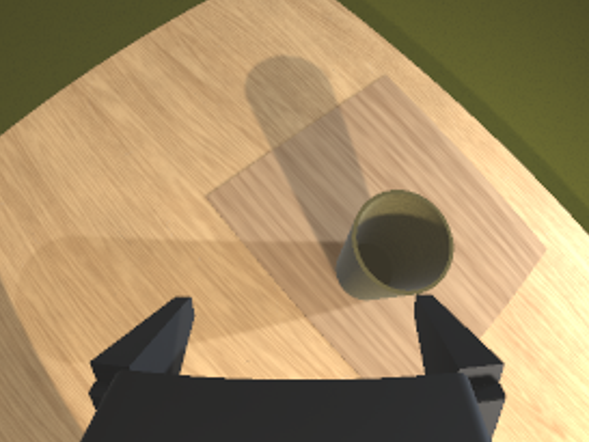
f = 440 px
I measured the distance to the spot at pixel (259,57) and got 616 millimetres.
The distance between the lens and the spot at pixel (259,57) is 616 millimetres.
